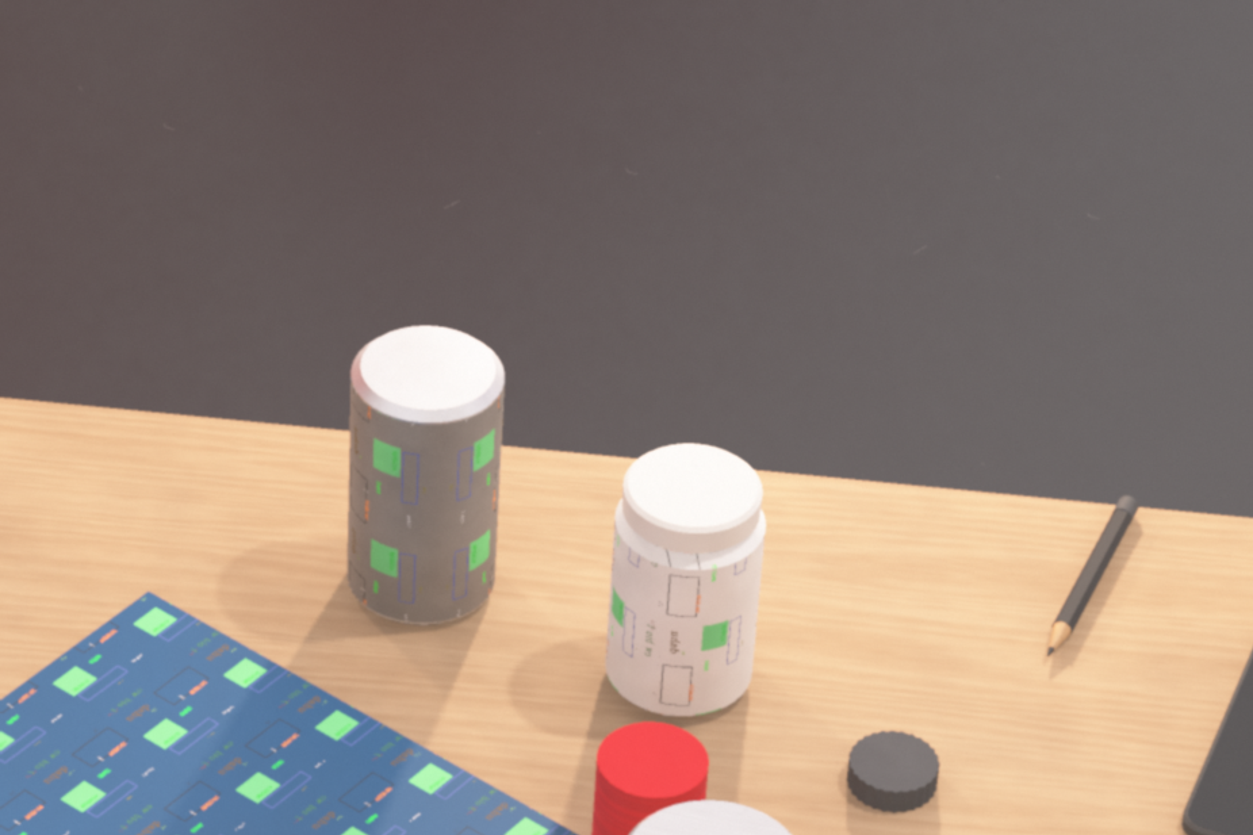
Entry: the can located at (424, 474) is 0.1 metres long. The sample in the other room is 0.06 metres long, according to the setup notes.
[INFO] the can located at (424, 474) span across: 0.05 metres
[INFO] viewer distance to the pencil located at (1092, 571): 1.7 metres
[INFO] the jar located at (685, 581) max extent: 0.09 metres
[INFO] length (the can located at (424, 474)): 0.1 metres
